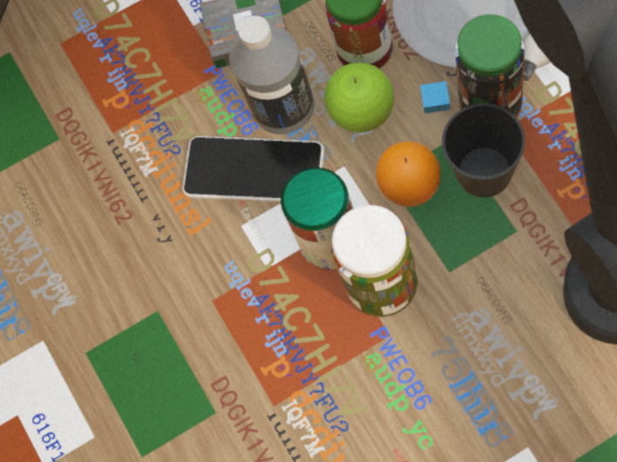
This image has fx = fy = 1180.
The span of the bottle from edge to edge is 67 mm.
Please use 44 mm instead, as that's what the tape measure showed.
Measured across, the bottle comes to 44 mm.
